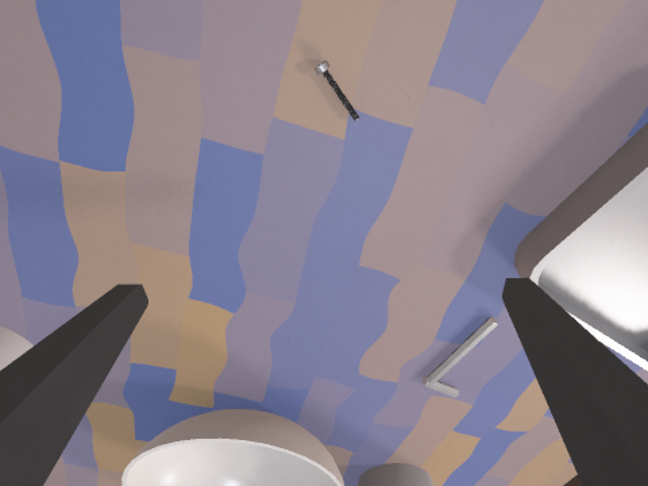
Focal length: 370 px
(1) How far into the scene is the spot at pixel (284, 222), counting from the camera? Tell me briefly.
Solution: Approximately 182 millimetres.
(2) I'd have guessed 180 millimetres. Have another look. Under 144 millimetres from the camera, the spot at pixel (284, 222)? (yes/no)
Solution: no
